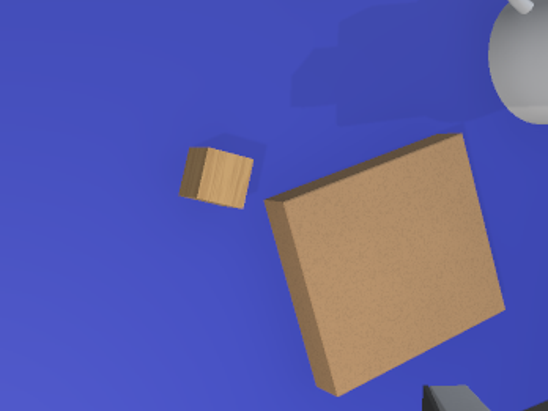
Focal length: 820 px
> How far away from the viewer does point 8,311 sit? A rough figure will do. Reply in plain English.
16 inches, roughly.
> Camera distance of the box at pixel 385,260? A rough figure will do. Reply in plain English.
Close to 19 inches.
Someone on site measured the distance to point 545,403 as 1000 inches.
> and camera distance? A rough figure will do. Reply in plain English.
1000 inches can't be right. It looks like about 62 inches.
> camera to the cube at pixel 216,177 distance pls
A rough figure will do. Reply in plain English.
The camera is 17 inches from the cube at pixel 216,177.
